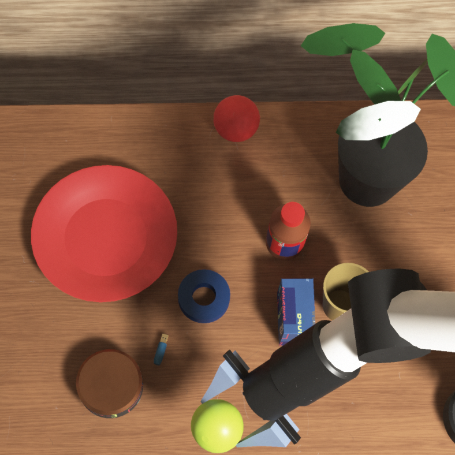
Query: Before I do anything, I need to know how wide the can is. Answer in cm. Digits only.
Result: 8.5
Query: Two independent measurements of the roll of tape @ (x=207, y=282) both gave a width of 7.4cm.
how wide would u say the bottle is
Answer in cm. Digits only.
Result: 5.4
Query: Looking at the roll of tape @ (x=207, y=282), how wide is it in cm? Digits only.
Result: 7.4
